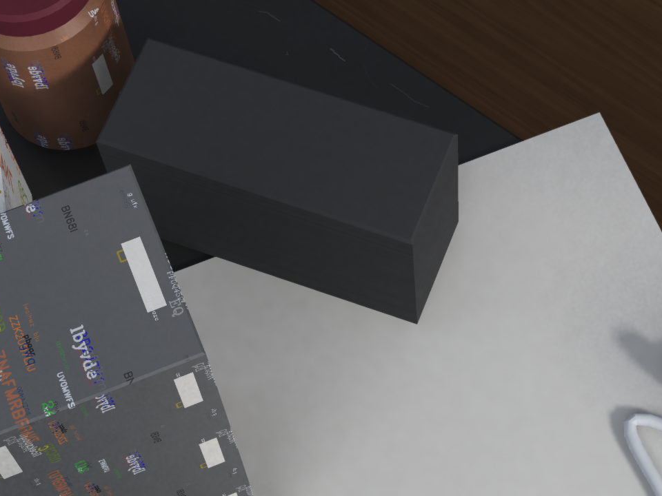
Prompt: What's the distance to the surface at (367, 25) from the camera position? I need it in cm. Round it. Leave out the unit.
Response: 173

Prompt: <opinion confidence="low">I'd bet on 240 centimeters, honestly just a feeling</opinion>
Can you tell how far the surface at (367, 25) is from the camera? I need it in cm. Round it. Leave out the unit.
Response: 173

